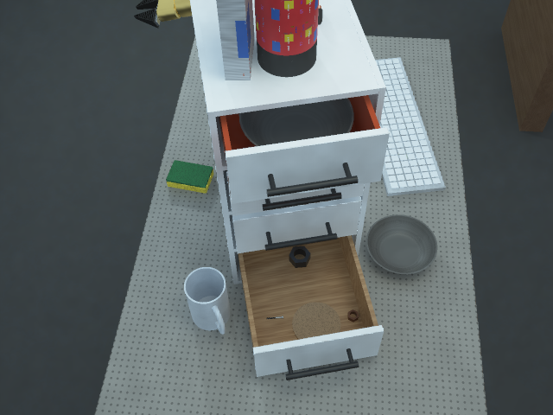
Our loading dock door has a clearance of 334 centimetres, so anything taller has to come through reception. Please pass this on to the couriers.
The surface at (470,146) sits 253 centimetres from the camera.
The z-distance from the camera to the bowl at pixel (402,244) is 131 centimetres.
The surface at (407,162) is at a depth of 142 centimetres.
